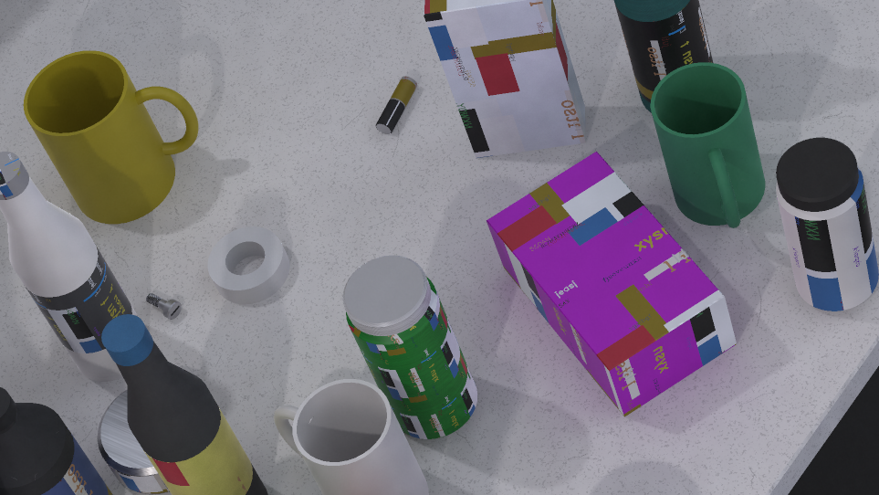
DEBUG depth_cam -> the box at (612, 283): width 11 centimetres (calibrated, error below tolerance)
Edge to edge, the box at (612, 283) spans 11 centimetres.
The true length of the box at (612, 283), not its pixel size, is 18 centimetres.
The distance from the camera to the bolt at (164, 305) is 195 centimetres.
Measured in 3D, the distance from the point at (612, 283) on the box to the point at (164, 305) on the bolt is 37 centimetres.
